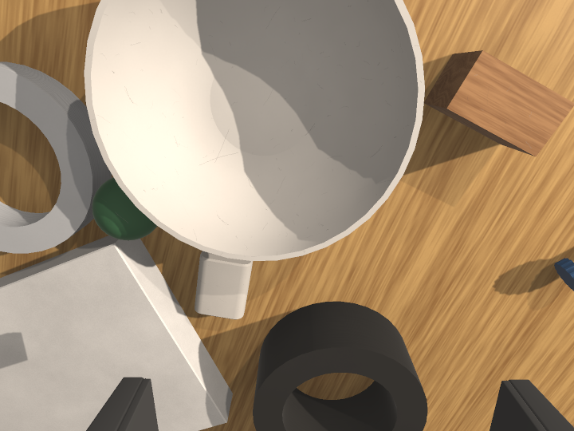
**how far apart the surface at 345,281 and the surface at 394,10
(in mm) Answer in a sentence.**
From the surface at 345,281 to the surface at 394,10 it is 170 mm.

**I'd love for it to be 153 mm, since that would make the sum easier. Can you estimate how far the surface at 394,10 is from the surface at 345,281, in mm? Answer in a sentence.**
The Euclidean distance from the surface at 345,281 to the surface at 394,10 measures 170 mm.

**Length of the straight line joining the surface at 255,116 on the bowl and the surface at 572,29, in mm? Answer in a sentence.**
Between the surface at 255,116 on the bowl and the surface at 572,29, the distance is 181 mm.

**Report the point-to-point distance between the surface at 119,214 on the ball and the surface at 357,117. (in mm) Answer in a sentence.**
Taking depth into account, the surface at 119,214 on the ball and the surface at 357,117 are 143 mm apart.

